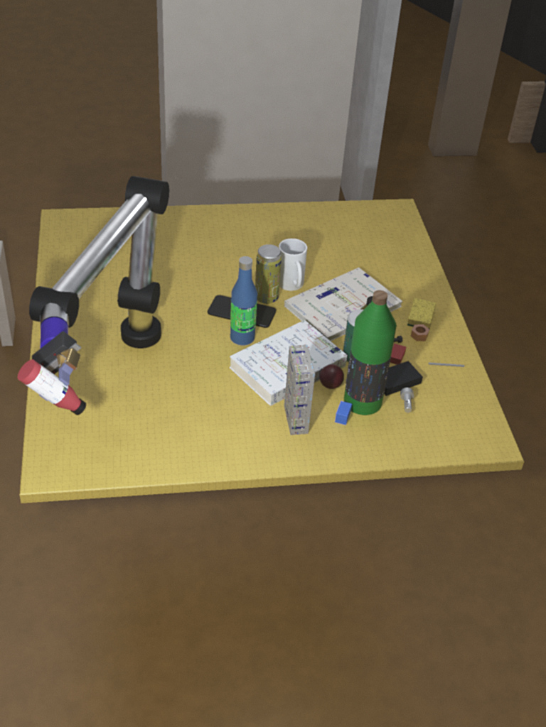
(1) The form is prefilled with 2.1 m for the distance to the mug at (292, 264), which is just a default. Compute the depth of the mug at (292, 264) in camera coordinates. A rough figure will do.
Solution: 2.4 m or so.
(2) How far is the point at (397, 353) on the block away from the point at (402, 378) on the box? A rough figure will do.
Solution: About 0.1 m apart.
